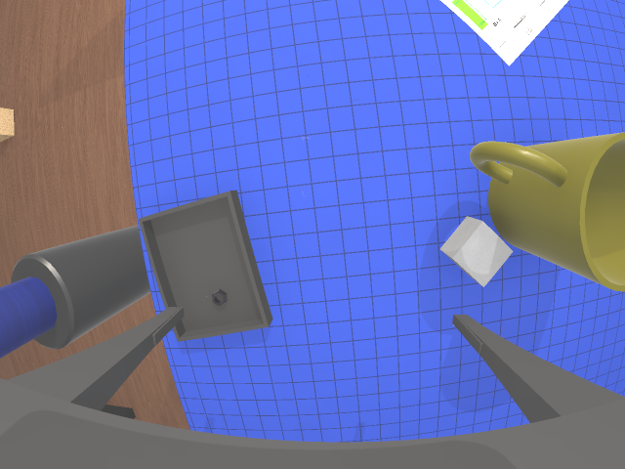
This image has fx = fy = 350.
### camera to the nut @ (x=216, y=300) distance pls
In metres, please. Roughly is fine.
Approximately 0.24 m

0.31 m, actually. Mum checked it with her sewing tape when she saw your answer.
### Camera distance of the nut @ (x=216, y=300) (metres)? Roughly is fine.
0.31 m

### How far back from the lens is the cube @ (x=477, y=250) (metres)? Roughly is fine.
Approximately 0.25 m

